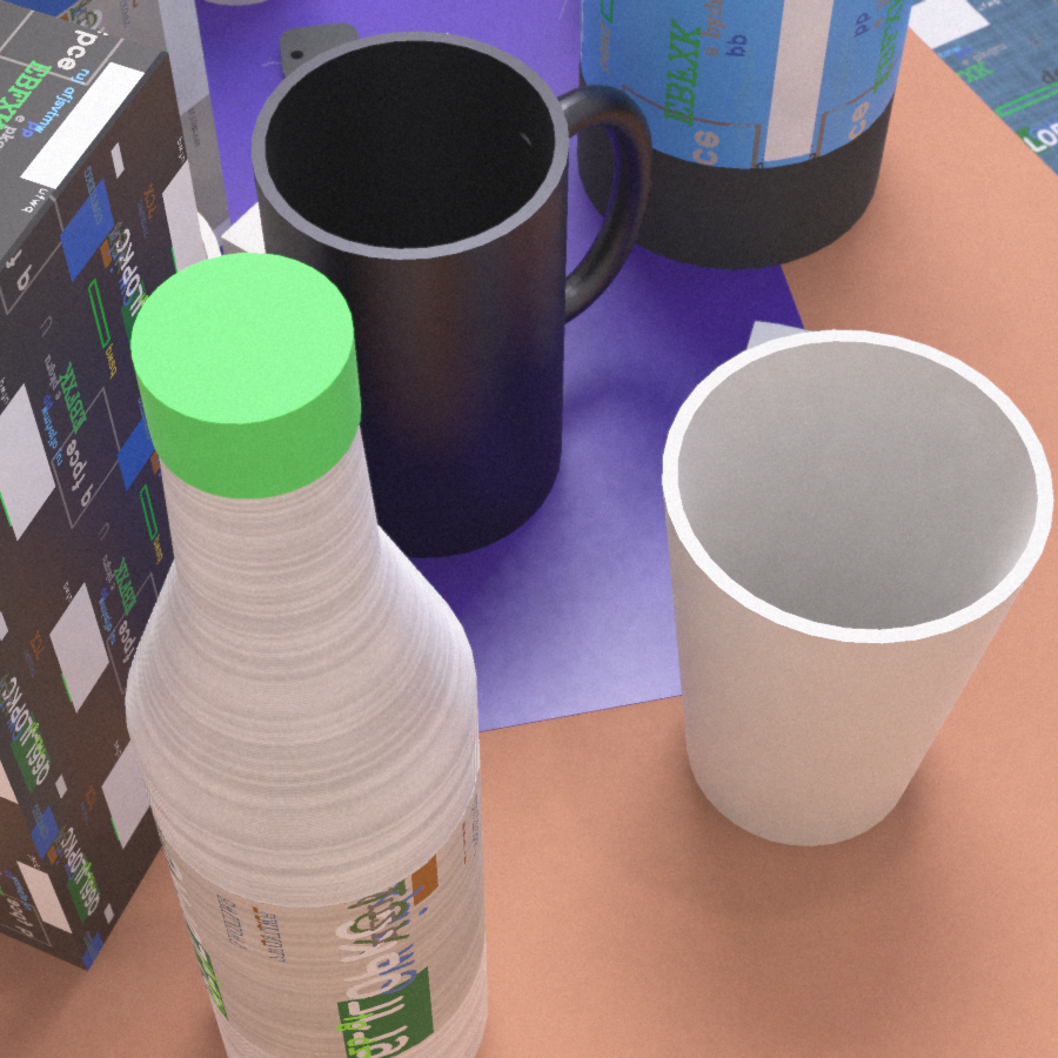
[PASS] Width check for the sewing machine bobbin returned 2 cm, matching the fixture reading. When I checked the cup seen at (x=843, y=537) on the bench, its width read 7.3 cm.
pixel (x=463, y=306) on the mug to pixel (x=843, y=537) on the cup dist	10.3 cm
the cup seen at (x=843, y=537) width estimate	7.3 cm
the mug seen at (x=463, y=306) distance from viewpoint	47.1 cm
